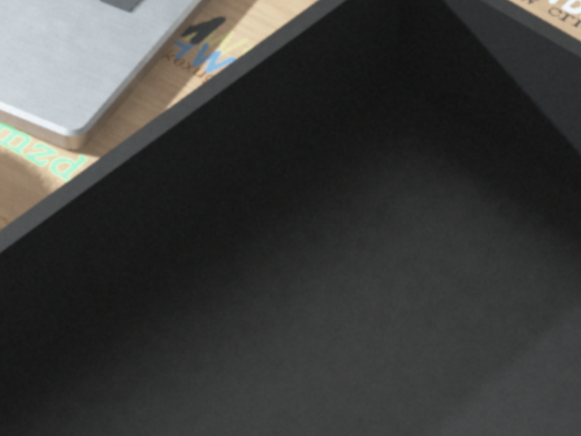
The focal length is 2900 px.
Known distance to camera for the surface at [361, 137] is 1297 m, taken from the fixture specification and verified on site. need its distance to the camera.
That 1297 m doesn't fit this picture. I'd estimate 1297 mm.

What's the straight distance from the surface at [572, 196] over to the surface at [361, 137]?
About 97 mm.

